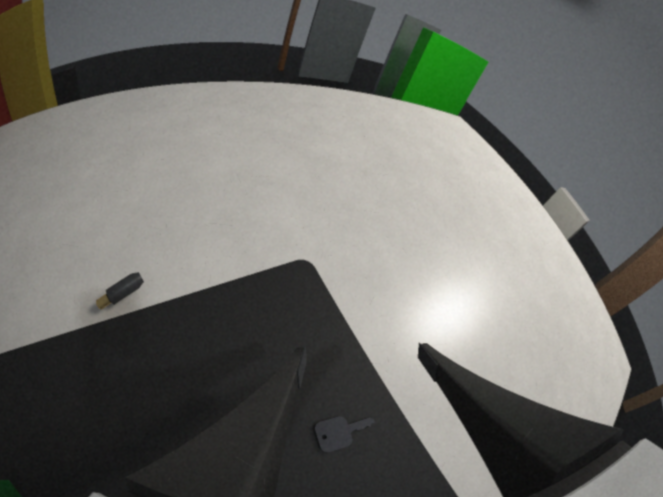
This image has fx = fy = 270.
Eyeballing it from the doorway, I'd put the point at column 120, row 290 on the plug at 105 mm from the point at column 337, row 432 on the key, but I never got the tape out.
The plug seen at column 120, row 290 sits 175 mm from the camera.
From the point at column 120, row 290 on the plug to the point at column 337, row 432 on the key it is 206 mm.
